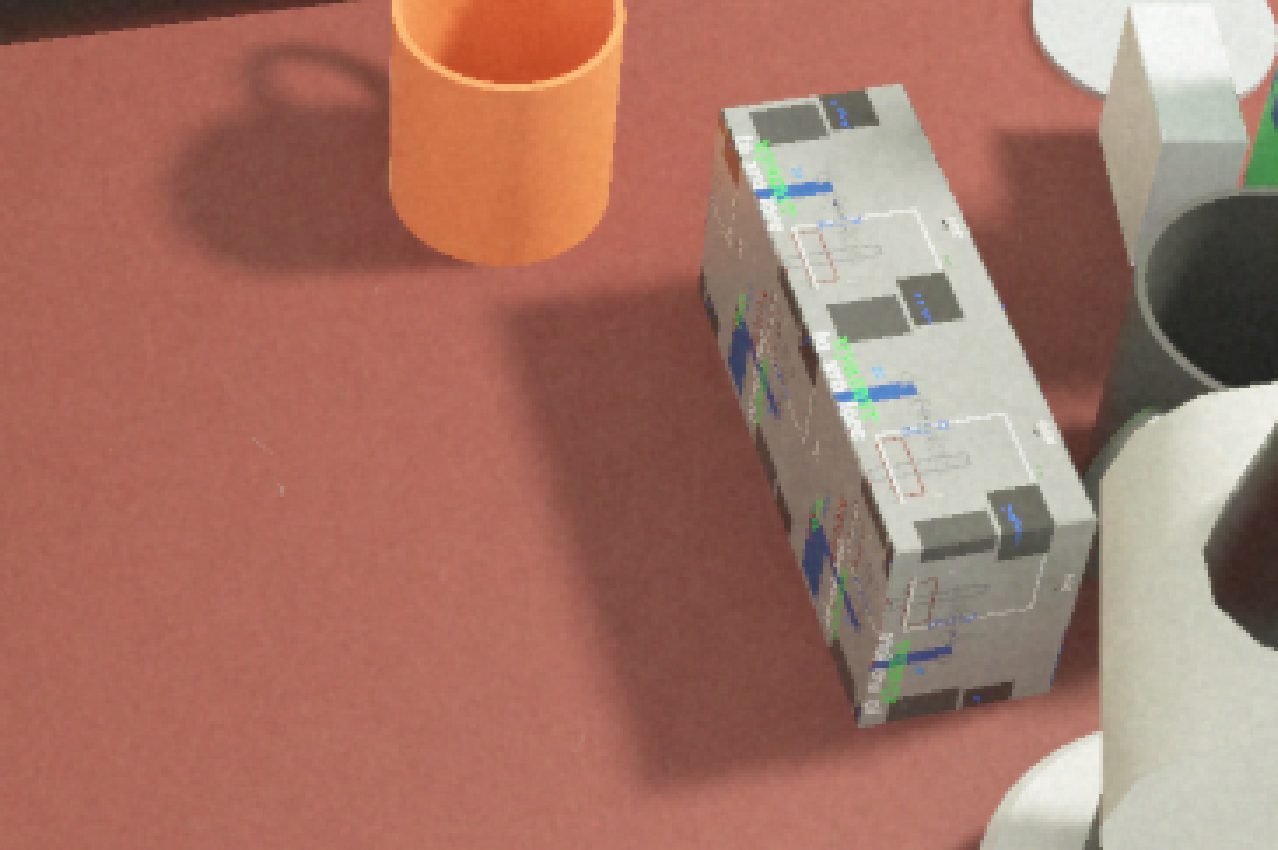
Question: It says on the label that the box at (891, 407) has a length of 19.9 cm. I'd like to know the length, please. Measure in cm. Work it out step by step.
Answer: True size = 19.9 cm (from the question)
So the length is 19.9 cm.
